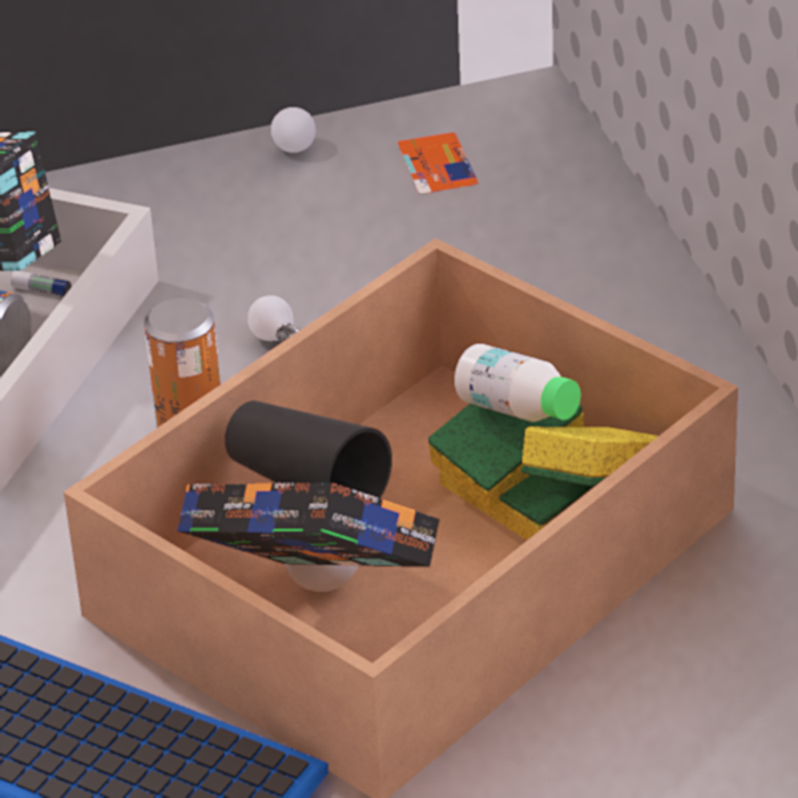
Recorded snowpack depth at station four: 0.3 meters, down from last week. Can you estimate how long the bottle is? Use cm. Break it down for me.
Depth: about 225.4 cm
Endpoints: (456, 368), (578, 403)
Size in pixels = sqrt((578 - 456)^2 + (403 - 368)^2) = 127 px
Focal length: about 3020 px
True size = depth * size in pixels / focal length = 225.4 * 127 / 3020 = 9.5 cm
